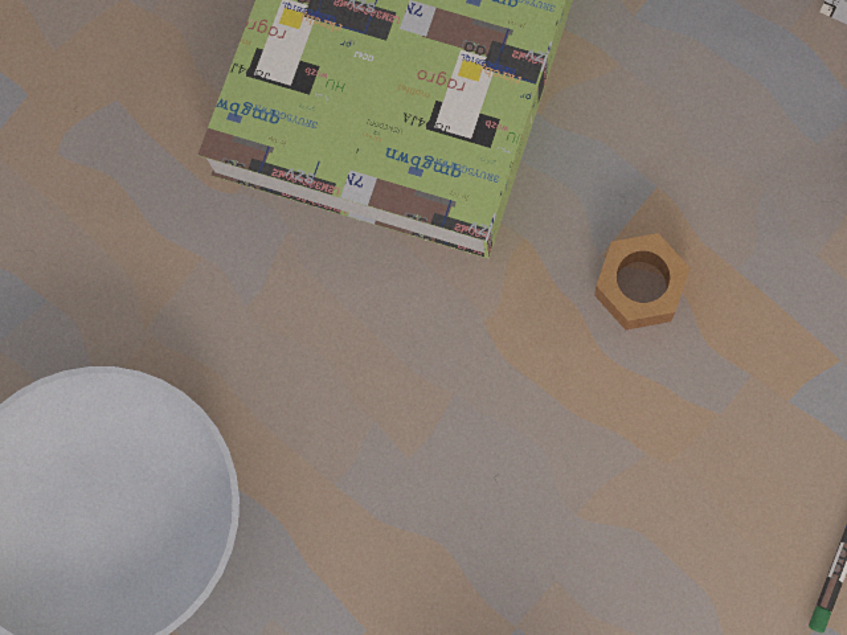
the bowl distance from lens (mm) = 696
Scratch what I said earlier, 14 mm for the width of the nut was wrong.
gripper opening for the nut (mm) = 38
